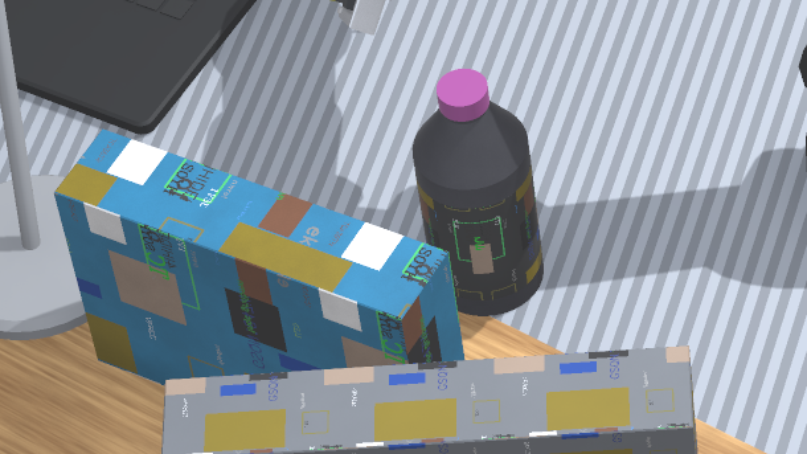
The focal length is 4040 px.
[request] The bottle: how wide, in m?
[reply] Roughly 0.07 m.
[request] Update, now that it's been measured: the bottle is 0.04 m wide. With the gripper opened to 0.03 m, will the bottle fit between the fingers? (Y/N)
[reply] N.
